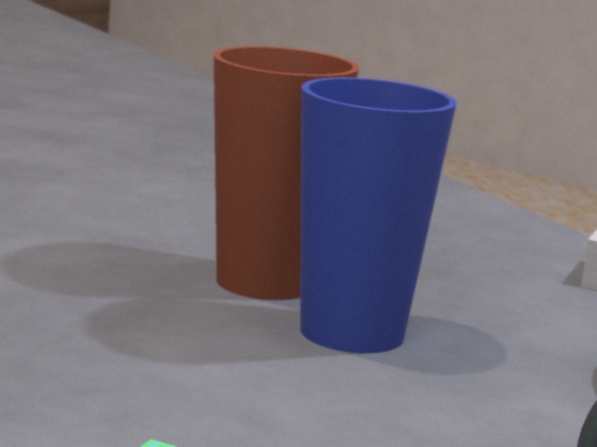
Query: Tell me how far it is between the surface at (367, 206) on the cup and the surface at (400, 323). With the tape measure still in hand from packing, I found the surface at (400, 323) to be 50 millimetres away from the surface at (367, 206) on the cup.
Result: 50 millimetres
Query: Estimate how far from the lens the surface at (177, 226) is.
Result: ~659 millimetres
